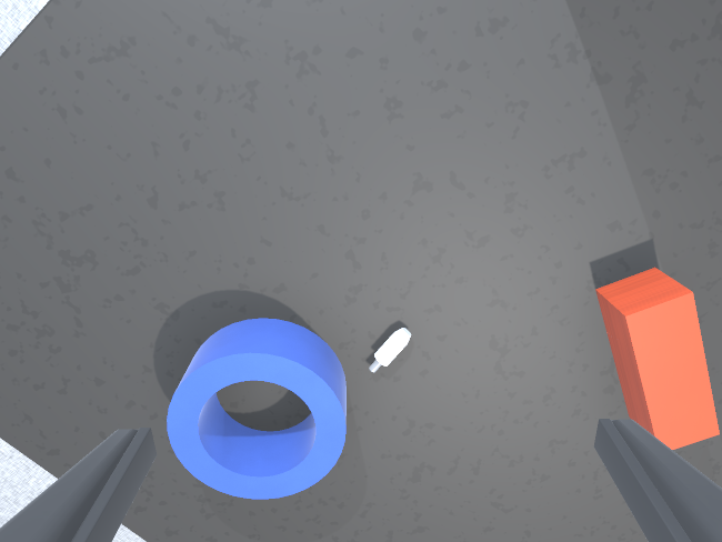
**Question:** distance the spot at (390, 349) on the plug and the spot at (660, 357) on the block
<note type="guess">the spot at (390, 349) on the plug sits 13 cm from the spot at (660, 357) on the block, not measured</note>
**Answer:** approximately 17.5 cm

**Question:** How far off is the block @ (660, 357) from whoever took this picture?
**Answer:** approximately 33.6 cm

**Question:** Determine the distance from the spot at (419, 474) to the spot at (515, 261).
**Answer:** approximately 19 cm

